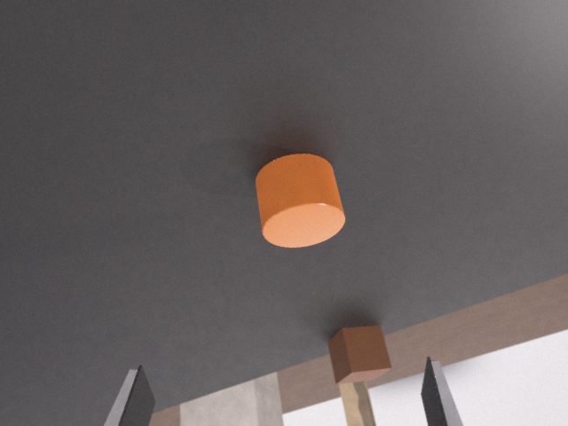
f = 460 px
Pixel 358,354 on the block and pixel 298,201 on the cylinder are 22.1 centimetres apart.
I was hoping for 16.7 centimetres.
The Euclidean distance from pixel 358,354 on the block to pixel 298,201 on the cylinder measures 22.1 centimetres.
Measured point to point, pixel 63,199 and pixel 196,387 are 30.7 centimetres apart.
